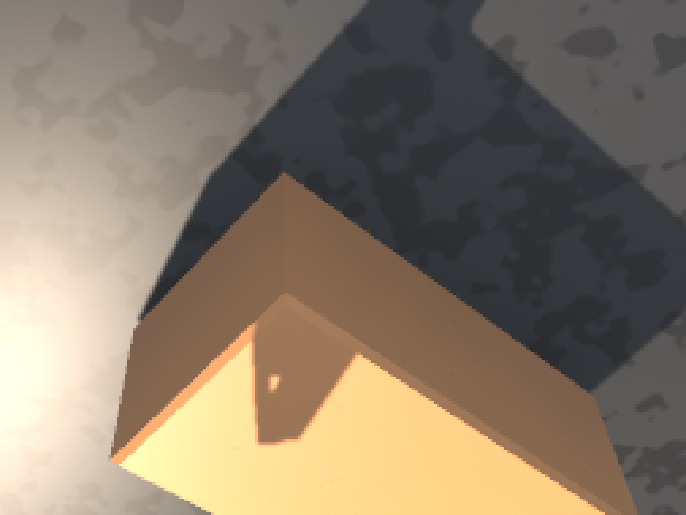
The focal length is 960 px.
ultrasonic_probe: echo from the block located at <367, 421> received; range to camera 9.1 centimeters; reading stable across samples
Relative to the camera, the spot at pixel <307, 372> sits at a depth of 8.7 centimeters.
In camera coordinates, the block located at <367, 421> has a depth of 9.1 centimeters.
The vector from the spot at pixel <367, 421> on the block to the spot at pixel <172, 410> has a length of 1.8 centimeters.
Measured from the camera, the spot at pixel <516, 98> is 9.7 centimeters away.
